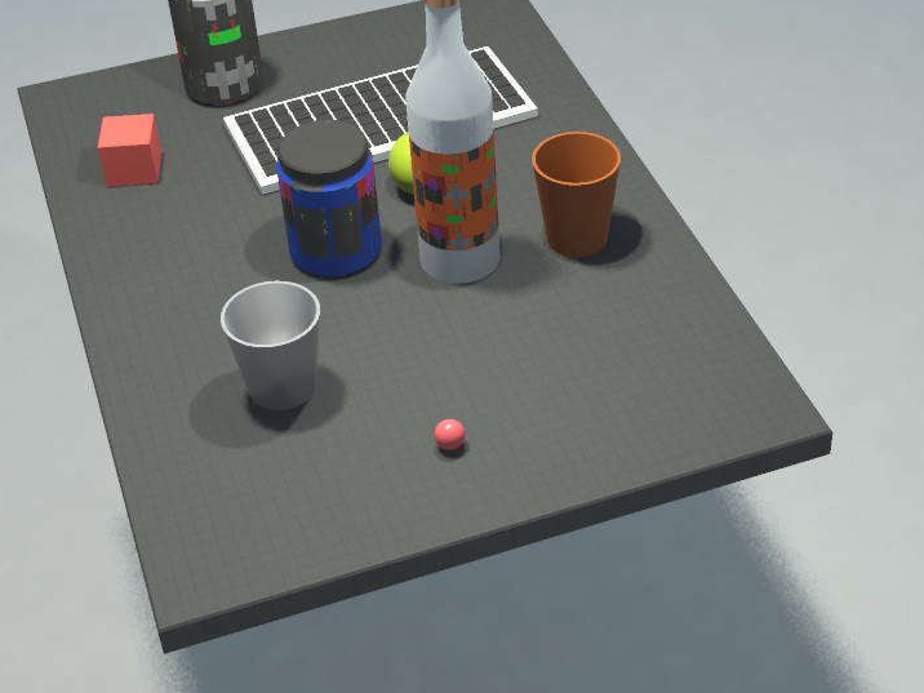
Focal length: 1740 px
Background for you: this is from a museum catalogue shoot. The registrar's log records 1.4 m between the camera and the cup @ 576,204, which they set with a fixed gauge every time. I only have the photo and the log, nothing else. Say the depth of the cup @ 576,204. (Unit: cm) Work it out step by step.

Depth: about 140.0 cm (given)
So the depth is 140.0 cm.
